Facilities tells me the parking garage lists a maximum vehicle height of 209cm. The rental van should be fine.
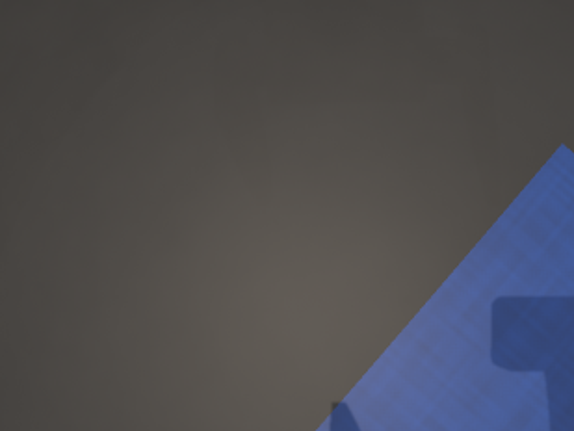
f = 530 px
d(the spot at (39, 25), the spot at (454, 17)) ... 24cm
